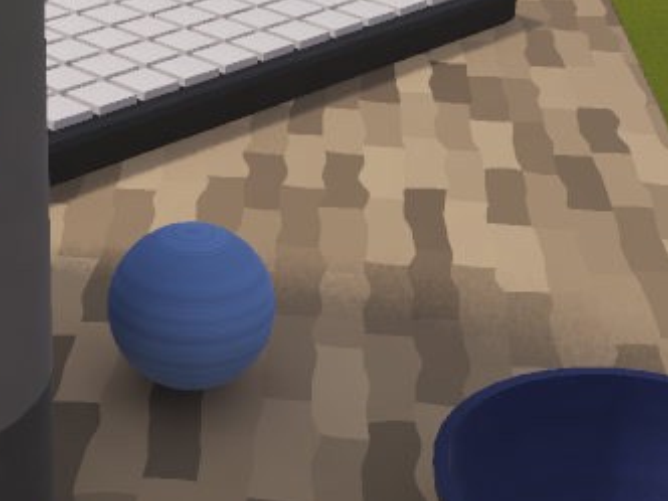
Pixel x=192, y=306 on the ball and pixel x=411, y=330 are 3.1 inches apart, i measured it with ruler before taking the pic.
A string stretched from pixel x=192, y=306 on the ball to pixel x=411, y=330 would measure 3.1 inches.
